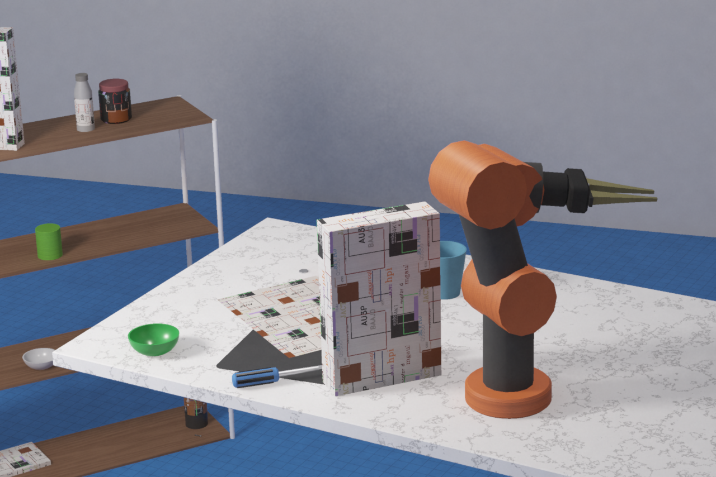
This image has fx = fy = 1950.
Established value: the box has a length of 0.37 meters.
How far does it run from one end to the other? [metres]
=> 0.37
